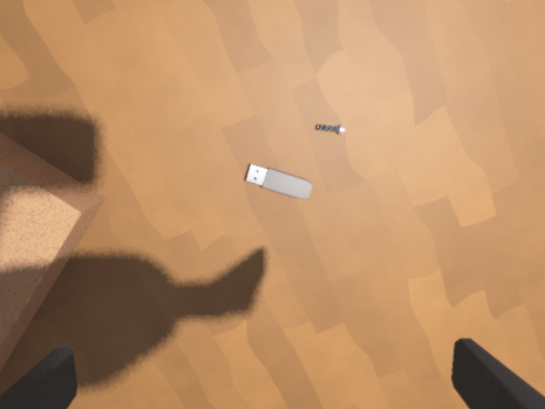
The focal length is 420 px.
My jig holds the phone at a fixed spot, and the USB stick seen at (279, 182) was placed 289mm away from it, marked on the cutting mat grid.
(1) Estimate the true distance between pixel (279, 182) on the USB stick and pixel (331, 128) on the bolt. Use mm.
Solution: 50
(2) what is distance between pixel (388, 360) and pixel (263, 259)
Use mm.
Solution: 128
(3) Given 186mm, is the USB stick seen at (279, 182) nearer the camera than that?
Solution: Nope
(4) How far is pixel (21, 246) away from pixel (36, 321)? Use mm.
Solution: 88
